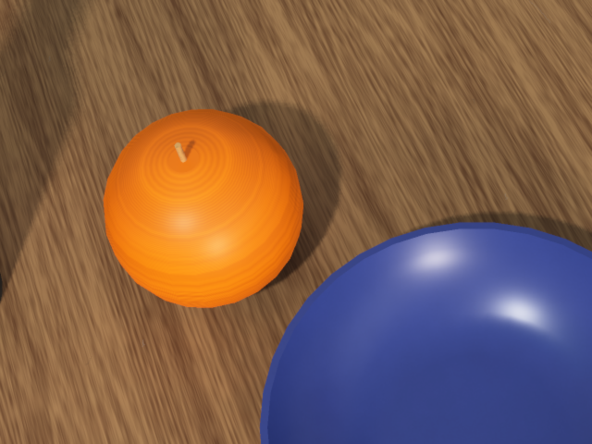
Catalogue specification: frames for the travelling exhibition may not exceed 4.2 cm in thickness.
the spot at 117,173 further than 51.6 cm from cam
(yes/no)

no

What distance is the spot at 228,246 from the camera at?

41.1 cm

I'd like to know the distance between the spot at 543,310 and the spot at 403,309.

5.7 cm

